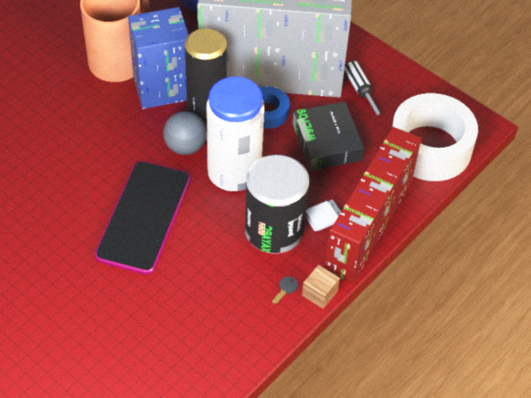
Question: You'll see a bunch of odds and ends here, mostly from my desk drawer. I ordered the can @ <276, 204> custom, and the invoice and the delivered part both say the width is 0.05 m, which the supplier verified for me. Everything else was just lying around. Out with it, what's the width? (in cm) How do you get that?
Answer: Actual size ≈ 5.0 cm (given)
No estimate is needed, so the answer is 5.0 cm.
